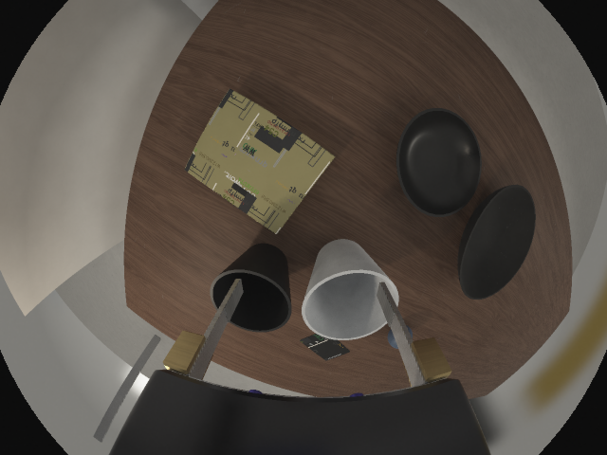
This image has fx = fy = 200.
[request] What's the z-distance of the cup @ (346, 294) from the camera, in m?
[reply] Roughly 0.237 meters.
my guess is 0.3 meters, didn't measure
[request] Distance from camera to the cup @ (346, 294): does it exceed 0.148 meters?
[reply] Yes.
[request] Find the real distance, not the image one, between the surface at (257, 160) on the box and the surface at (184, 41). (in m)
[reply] Roughly 0.444 meters.
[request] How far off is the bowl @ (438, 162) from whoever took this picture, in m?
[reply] Roughly 0.194 meters.
